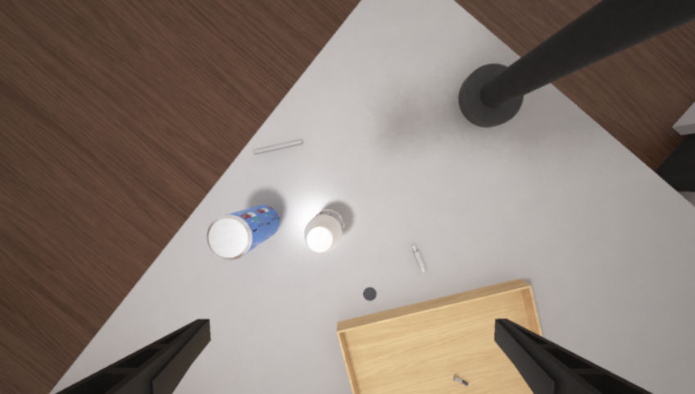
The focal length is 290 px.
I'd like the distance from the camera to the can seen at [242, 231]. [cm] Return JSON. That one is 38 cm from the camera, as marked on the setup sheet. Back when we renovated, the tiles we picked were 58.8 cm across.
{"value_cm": 38}
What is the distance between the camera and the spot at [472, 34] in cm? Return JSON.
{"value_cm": 50.5}
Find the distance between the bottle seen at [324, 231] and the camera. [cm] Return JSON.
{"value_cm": 40.2}
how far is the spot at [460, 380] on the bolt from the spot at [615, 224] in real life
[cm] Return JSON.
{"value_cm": 39}
